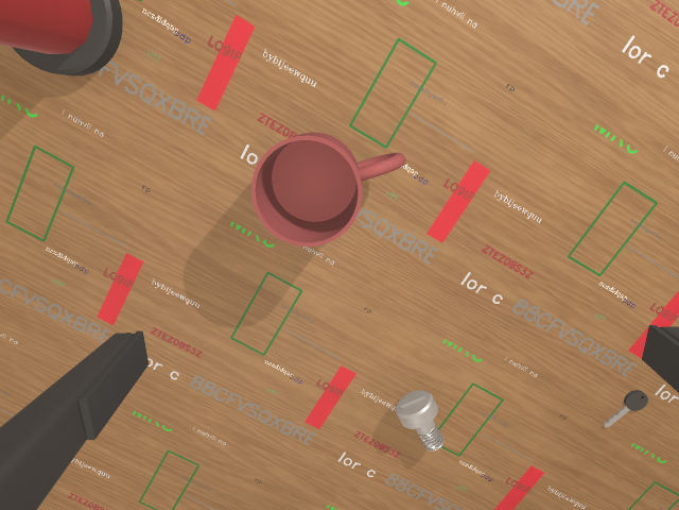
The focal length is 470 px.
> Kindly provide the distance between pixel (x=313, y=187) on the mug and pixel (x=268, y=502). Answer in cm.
34 centimetres
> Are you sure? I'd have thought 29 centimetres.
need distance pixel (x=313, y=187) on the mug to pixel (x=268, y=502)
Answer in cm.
34 centimetres
